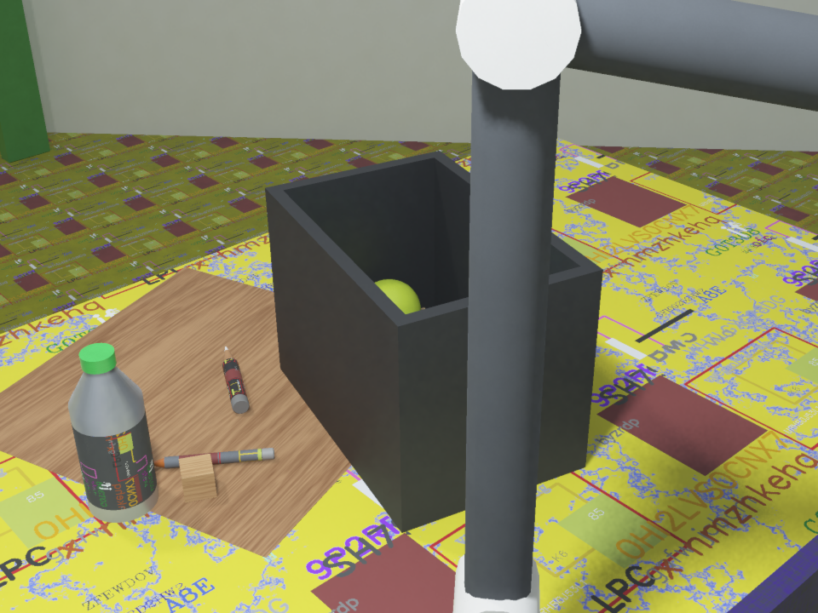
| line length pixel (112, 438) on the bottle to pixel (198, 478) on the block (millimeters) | 98 |
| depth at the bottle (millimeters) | 976 |
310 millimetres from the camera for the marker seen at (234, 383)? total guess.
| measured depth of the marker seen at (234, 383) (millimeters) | 1182 |
